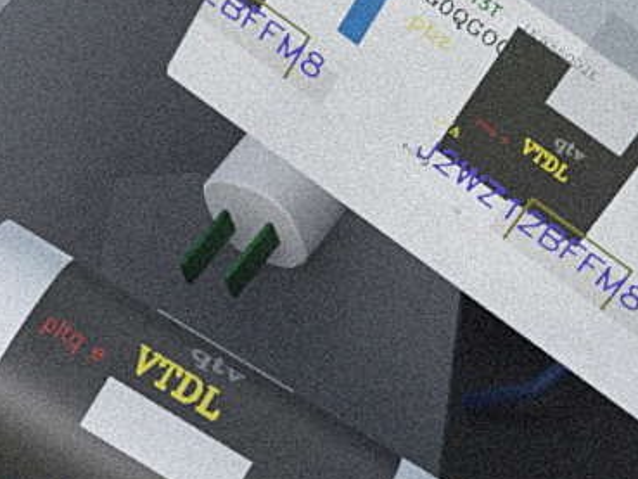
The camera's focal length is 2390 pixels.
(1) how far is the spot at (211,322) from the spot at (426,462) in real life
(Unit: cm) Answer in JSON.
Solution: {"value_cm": 6.6}
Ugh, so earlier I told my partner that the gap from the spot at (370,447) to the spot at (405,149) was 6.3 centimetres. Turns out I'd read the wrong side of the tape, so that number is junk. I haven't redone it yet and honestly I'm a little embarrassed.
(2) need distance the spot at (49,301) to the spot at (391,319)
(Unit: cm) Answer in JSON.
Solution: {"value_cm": 10}
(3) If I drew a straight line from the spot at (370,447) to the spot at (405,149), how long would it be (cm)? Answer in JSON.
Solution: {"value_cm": 5.9}
